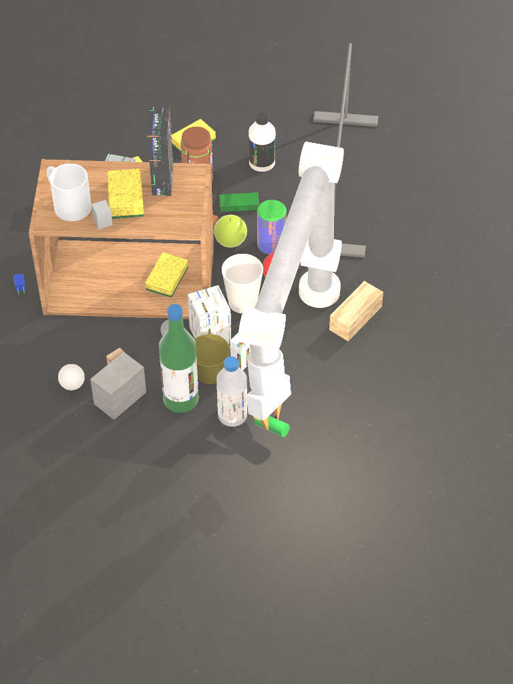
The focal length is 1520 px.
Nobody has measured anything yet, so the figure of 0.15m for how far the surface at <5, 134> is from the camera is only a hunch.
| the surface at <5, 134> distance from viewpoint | 3.77m |
